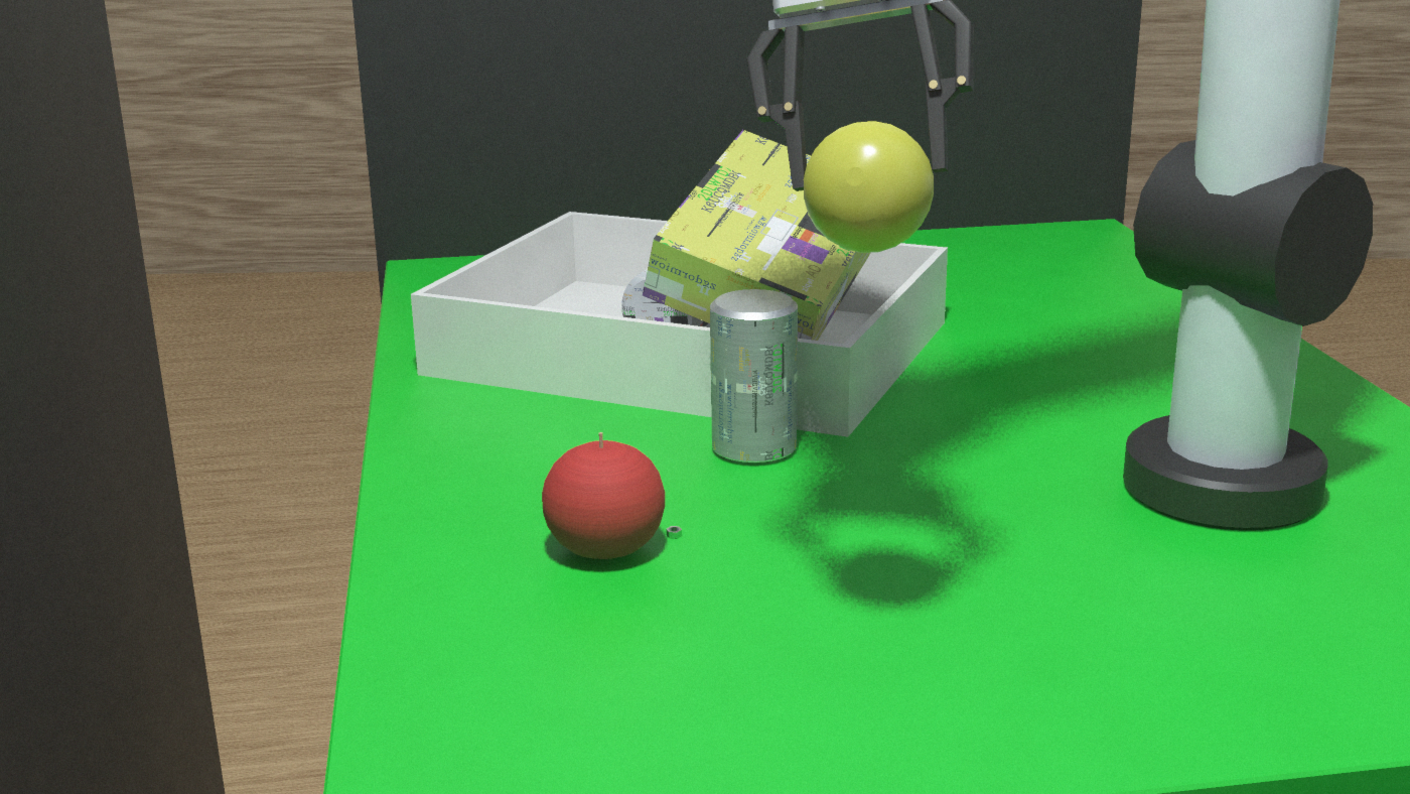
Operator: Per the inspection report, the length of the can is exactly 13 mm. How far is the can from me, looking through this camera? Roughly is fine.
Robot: Roughly 116 cm from the viewpoint.
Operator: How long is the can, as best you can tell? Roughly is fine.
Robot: Roughly 13 cm. The 13 mm figure must have the wrong number or unit.
